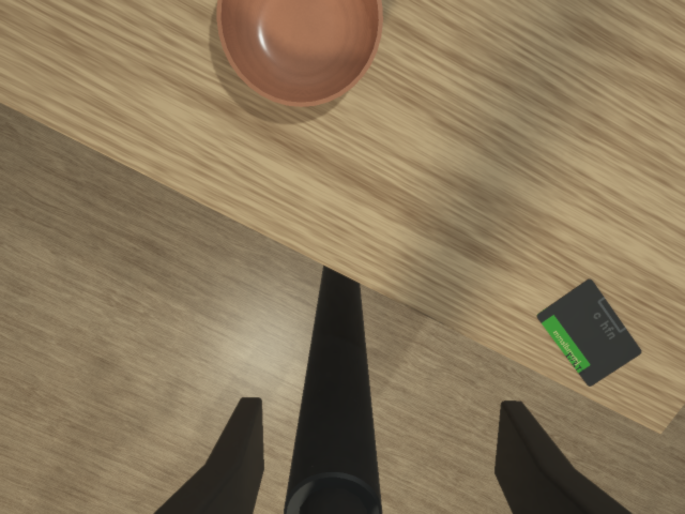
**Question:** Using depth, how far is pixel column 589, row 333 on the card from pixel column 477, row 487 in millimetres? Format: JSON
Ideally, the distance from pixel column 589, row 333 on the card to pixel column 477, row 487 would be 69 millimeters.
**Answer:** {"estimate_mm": 1257}

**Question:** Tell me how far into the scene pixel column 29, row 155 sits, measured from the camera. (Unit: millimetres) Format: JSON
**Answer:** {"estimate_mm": 1243}

